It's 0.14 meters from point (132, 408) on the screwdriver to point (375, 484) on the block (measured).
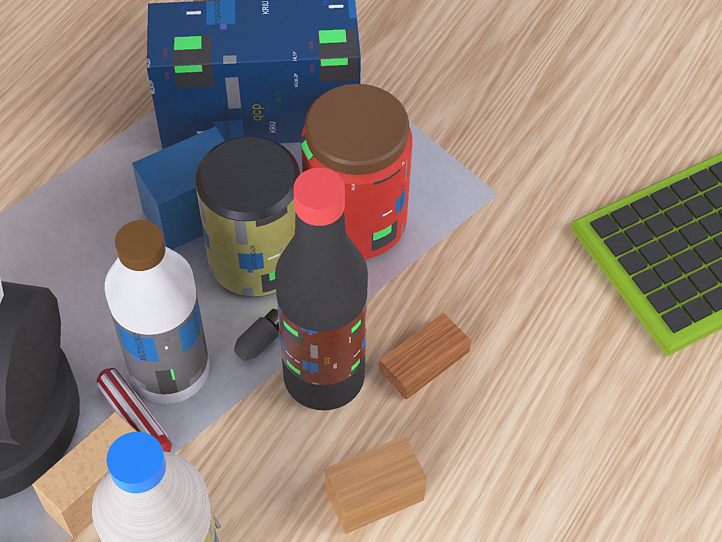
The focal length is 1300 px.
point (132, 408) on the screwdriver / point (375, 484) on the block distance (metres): 0.14
